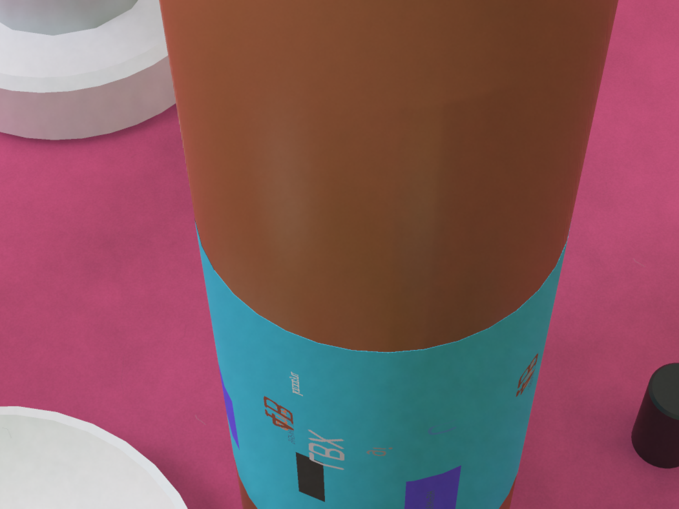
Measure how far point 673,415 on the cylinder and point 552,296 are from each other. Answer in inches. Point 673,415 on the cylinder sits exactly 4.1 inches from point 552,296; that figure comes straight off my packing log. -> 4.1
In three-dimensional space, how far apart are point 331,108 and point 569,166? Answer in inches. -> 2.1
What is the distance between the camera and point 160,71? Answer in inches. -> 17.3
